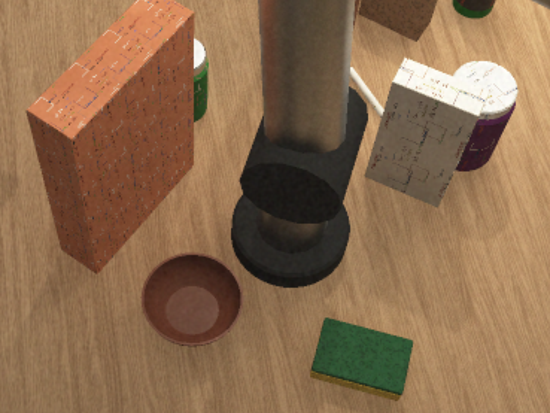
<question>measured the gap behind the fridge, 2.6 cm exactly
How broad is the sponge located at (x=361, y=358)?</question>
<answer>6.9 cm.</answer>
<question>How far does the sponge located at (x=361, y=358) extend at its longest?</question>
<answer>9.9 cm.</answer>
